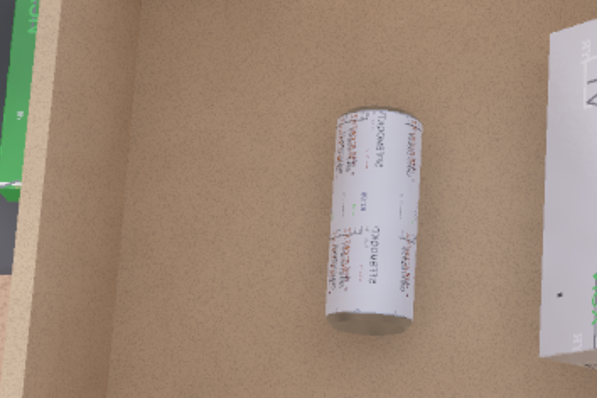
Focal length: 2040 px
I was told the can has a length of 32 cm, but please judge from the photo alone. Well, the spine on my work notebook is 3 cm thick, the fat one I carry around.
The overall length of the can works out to 14 cm.
